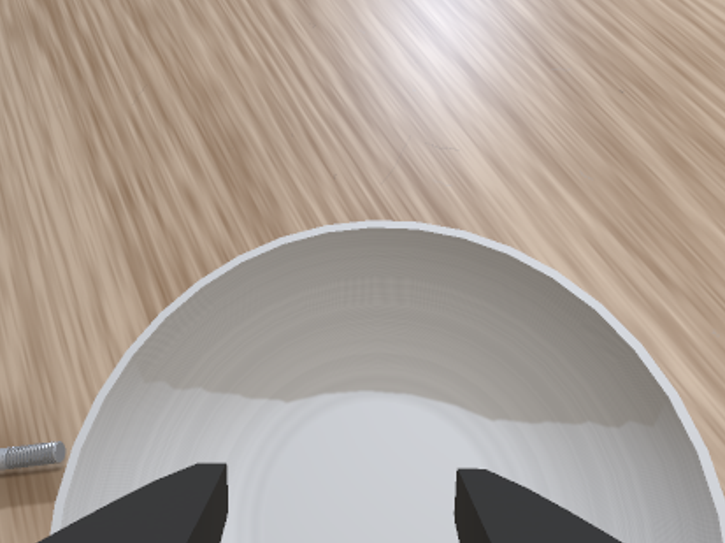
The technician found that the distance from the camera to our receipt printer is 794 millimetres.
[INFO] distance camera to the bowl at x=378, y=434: 214 millimetres
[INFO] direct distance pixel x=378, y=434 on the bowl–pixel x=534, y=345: 63 millimetres
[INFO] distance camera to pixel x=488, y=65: 292 millimetres
